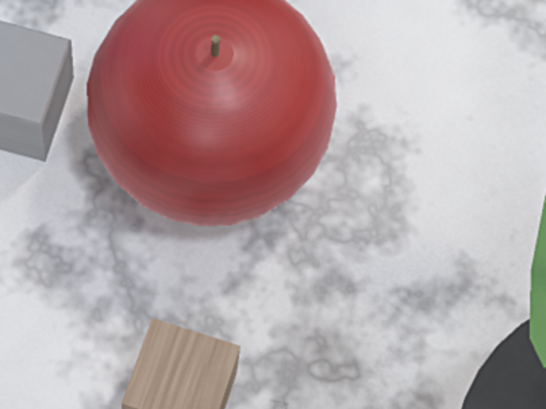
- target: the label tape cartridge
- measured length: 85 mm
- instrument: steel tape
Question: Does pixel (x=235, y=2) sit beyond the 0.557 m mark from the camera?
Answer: Yes

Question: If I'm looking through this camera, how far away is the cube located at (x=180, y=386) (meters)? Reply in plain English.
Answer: It's about 0.685 m away.

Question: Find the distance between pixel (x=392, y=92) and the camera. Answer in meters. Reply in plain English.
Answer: Pixel (x=392, y=92) sits about 0.752 m away.

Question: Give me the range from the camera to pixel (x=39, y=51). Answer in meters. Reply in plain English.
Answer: Around 0.718 m.

